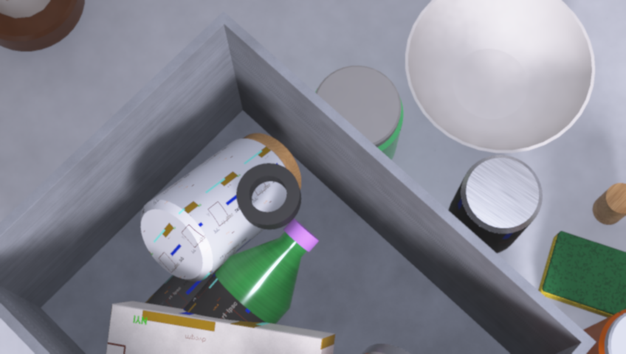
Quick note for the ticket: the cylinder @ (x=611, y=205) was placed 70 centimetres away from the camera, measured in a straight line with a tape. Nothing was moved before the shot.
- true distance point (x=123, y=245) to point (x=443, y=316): 24 centimetres.
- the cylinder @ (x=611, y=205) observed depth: 70 centimetres.
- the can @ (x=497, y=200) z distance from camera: 66 centimetres.
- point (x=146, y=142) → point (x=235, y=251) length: 9 centimetres.
